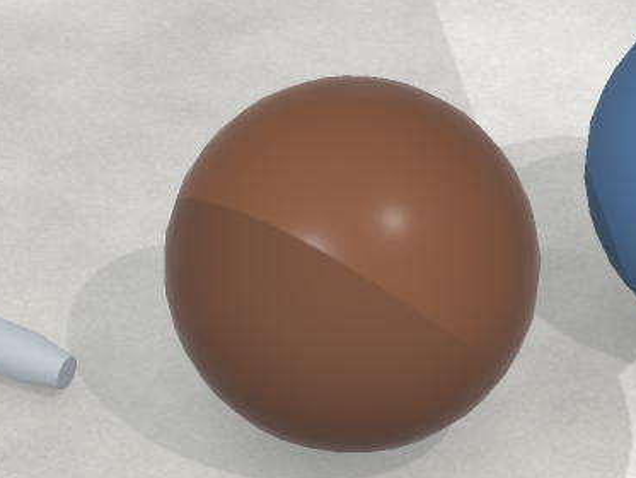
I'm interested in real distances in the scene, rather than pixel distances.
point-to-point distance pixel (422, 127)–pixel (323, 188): 18 mm.
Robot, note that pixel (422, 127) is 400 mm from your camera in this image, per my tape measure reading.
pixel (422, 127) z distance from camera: 400 mm.
